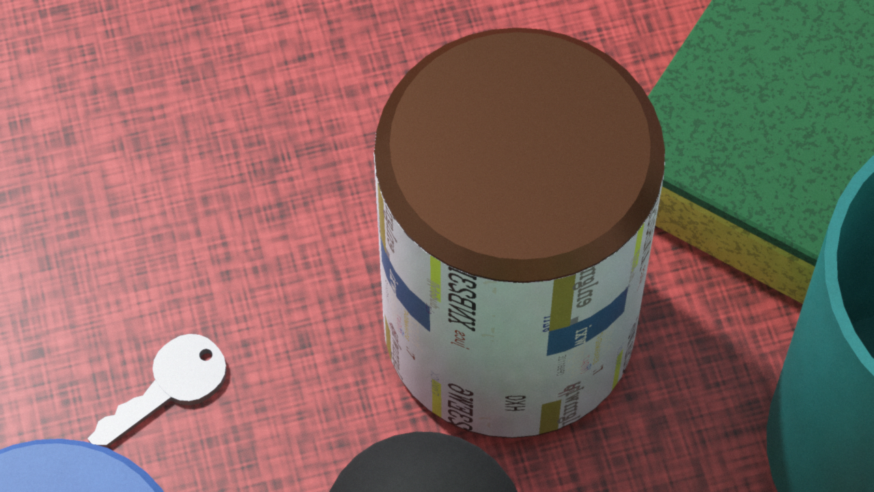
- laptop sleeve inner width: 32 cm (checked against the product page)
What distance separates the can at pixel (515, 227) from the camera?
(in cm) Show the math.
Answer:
Real span ≈ 7.1 cm
Endpoints: (378, 232), (653, 232)
Span in the image = 653 - 378 = 275 px
Focal length ≈ 2260 px
Distance from the camera = focal length × real span / span in the image = 2260 × 7.1 / 275 = 58.3 cm
